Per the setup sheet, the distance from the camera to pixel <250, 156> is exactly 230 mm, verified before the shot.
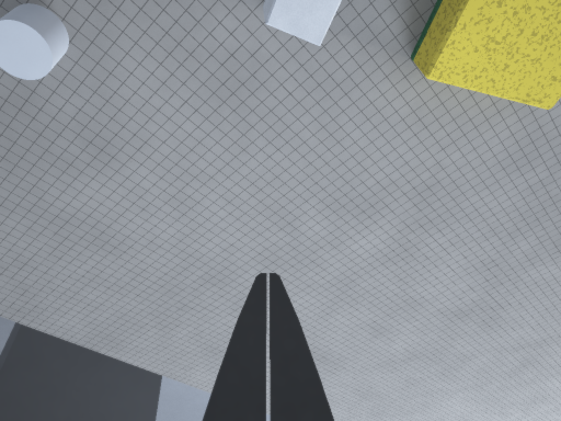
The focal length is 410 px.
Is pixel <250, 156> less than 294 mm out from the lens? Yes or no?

Yes

